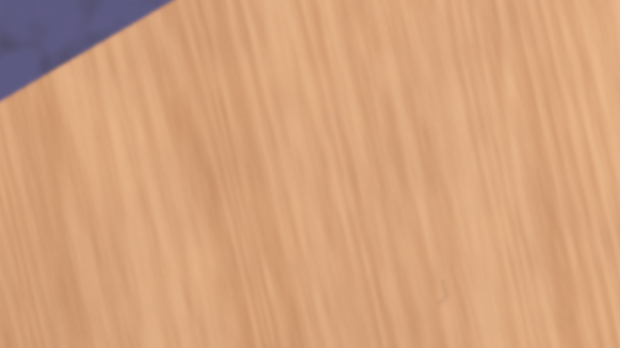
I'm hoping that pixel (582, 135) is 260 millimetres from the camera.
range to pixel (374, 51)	320 millimetres
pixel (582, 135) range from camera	327 millimetres
